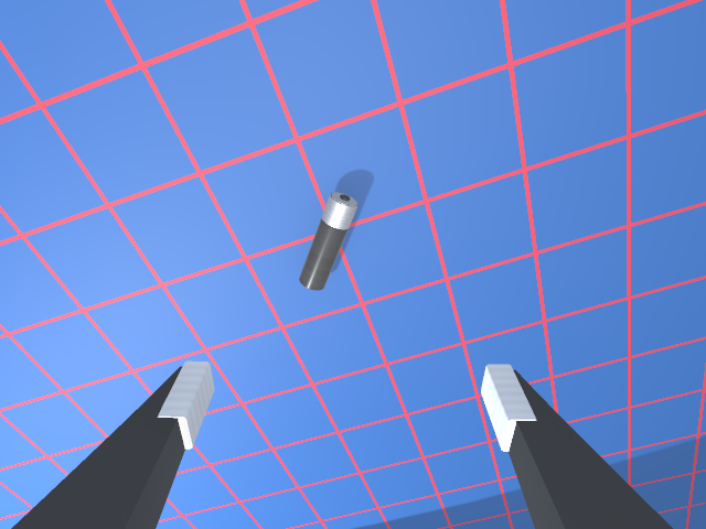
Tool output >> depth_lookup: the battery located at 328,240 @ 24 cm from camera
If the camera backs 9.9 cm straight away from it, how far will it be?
33.9 cm.
